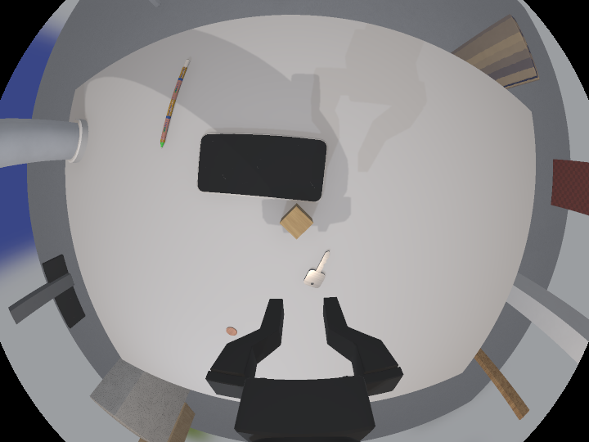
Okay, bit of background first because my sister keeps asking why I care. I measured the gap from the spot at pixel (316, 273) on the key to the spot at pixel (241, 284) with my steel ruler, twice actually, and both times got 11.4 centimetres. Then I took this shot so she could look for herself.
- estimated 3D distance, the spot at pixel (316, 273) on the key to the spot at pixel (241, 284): 11.4 centimetres.
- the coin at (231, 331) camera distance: 30.3 centimetres.
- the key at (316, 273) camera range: 27 centimetres.
